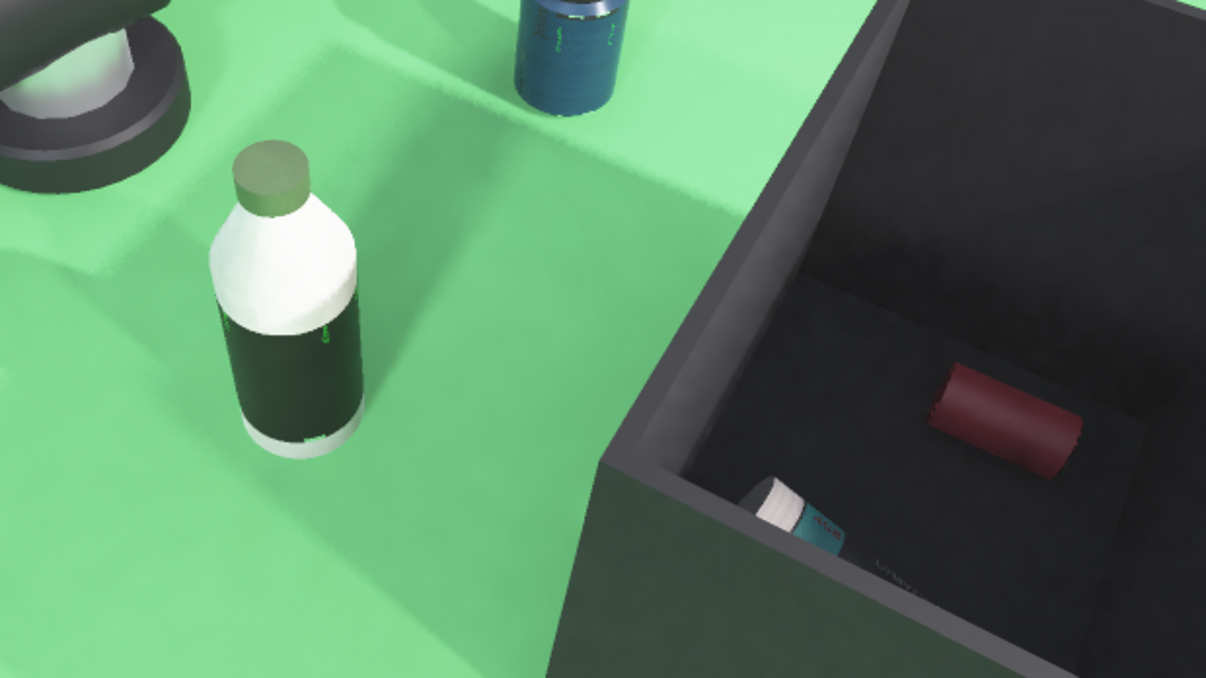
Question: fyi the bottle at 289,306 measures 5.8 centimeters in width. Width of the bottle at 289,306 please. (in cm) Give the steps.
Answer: Physical size ≈ 5.8 cm, as given
There's nothing to calculate: the width is 5.8 cm.
